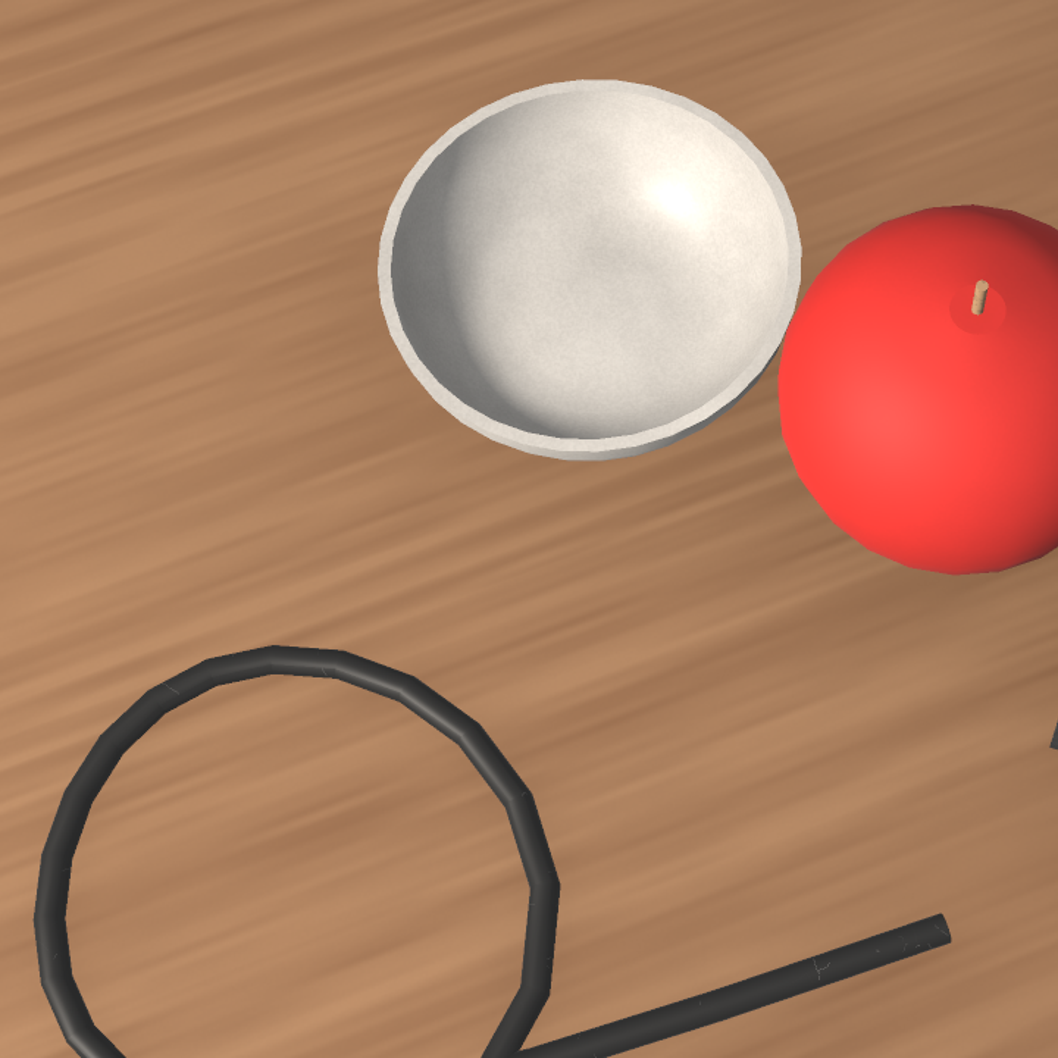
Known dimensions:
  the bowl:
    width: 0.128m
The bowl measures 0.128m across.
